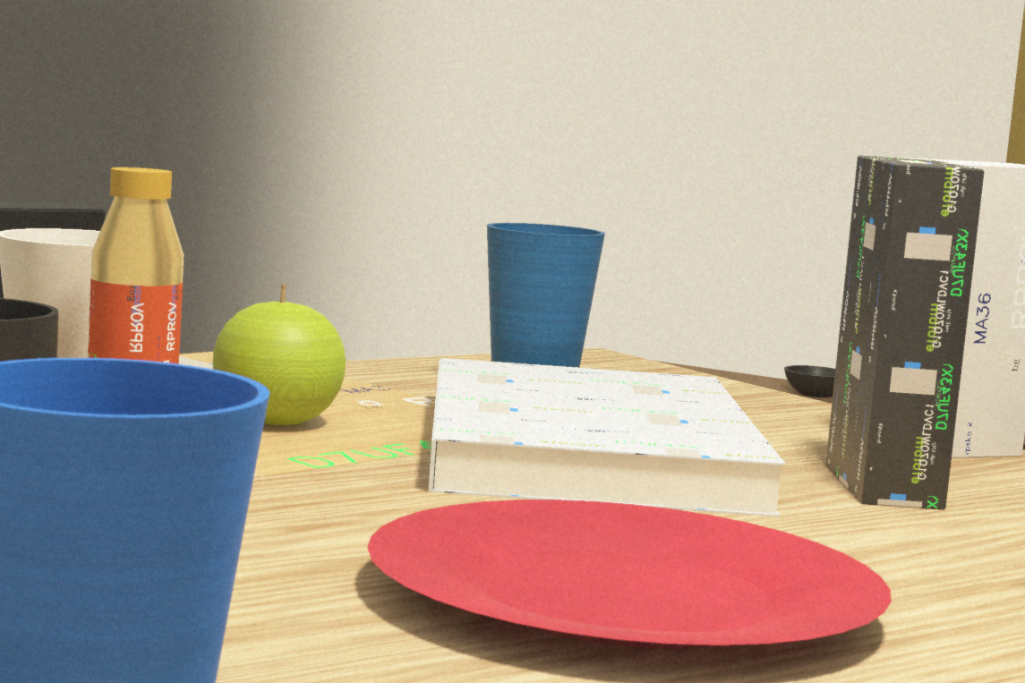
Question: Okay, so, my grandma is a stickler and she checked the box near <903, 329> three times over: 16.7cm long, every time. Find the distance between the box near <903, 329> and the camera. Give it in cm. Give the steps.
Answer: Actual size: about 16.7 cm (your figure)
Edge pixels: (884, 505), (921, 159)
Size in pixels = sqrt((921 - 884)^2 + (505 - 159)^2) = 348 px
Focal length: about 1830 px
Distance = focal length * actual size / size in pixels = 1830 * 16.7 / 348 = 87.8 cm
